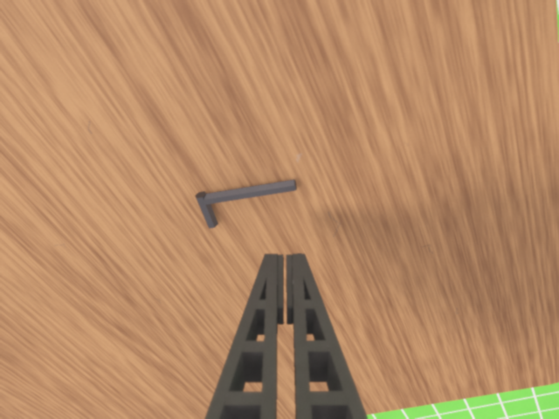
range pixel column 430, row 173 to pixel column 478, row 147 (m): 0.016
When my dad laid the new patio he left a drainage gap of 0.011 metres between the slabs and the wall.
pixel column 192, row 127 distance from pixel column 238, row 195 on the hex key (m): 0.027
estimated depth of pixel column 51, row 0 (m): 0.115
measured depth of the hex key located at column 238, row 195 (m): 0.146
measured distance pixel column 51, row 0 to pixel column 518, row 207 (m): 0.158
